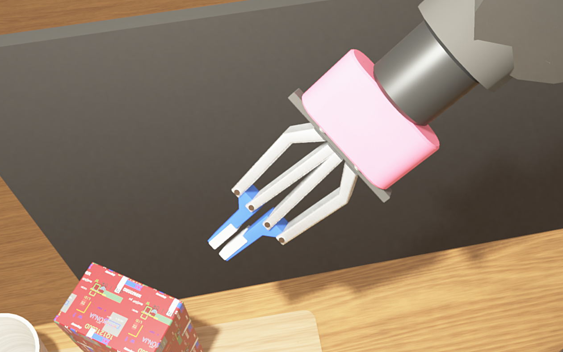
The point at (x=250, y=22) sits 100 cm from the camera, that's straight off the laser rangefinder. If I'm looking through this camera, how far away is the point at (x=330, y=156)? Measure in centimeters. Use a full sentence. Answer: The z-distance from the camera to the point at (x=330, y=156) is 54 cm.
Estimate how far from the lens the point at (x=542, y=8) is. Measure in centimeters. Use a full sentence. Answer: The distance between the lens and the point at (x=542, y=8) is 40.7 cm.
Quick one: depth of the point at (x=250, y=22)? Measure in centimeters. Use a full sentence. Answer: Measured from the camera, the point at (x=250, y=22) is 100 cm away.
